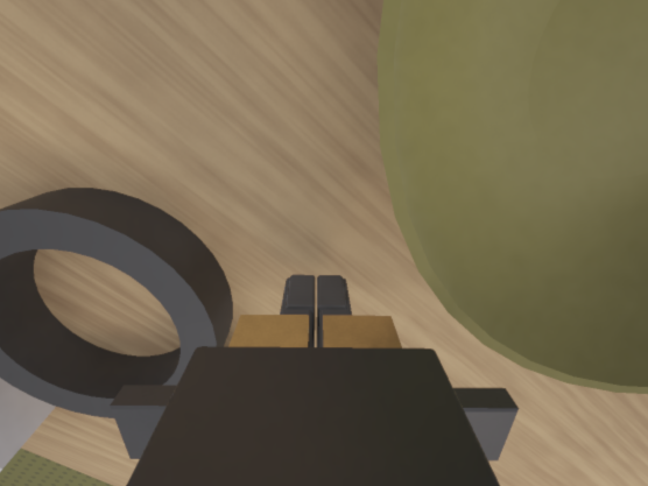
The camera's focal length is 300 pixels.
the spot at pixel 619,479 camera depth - 0.203 m
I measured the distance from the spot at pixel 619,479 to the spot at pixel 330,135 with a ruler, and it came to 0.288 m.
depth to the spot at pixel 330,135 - 0.105 m
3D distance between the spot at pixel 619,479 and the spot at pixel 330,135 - 0.288 m
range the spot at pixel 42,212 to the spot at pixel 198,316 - 0.059 m
